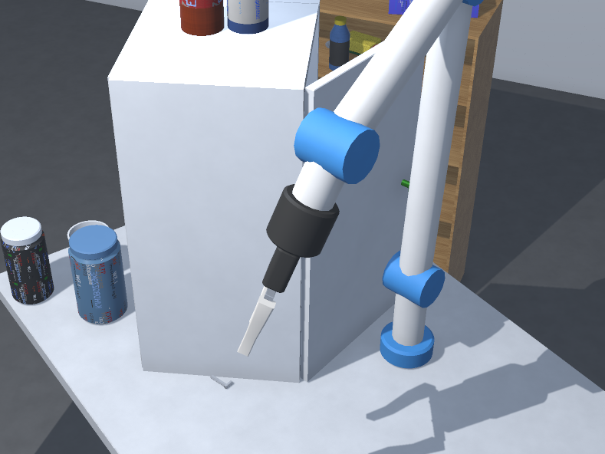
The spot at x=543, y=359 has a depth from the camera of 155 centimetres.
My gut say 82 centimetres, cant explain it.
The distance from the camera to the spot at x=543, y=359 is 155 centimetres.
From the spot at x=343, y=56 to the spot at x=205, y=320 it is 124 centimetres.
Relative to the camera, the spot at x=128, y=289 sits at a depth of 167 centimetres.
